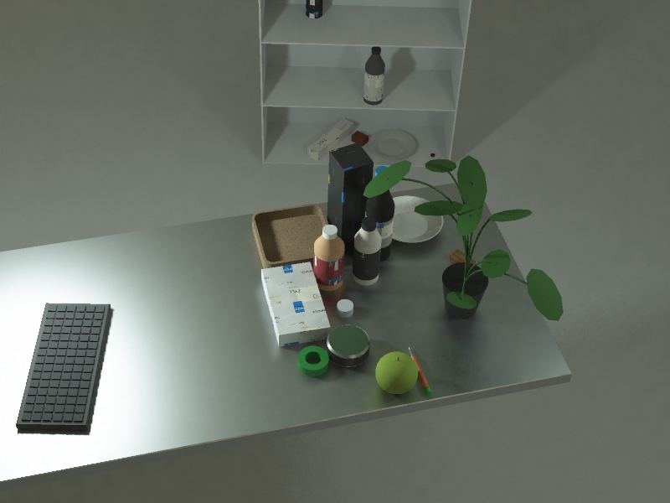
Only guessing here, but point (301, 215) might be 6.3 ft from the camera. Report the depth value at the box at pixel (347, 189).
7.5 ft
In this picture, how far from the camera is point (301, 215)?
8.1 ft
